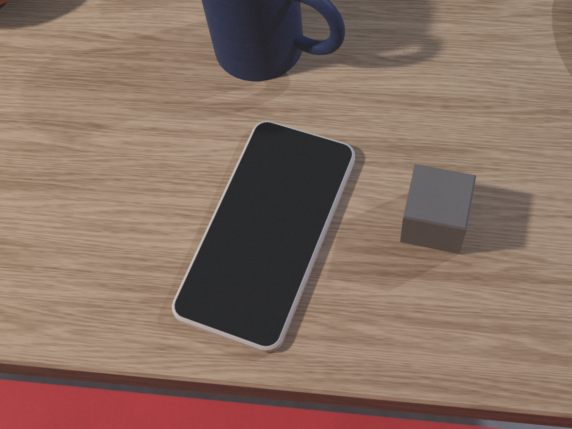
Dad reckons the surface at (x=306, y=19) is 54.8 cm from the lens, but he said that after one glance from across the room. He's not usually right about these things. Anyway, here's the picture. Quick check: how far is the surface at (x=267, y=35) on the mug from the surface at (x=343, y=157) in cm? 9.4 cm
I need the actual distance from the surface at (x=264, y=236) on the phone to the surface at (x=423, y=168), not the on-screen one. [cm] 10.8 cm
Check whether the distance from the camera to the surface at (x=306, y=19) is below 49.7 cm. no
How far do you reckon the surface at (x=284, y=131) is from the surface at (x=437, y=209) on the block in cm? 12.3 cm
